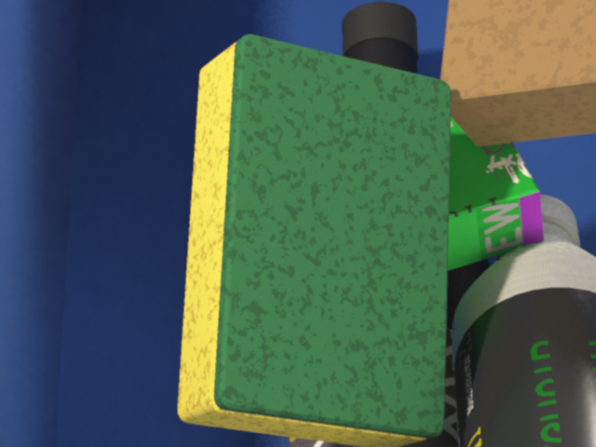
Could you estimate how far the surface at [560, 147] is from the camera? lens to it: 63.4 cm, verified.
From what you told me, 63.4 cm.
